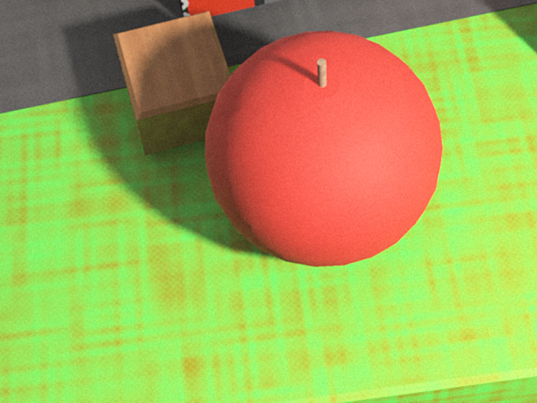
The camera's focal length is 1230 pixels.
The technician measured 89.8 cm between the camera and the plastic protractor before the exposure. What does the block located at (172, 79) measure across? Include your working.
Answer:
Distance ≈ 40.1 cm
Edges: (129, 94), (227, 69)
Apparent size = √((227 - 129)² + (94 - 69)²) = 101 px
True size = distance × apparent size / focal length = 40.1 × 101 / 1230 = 3.3 cm
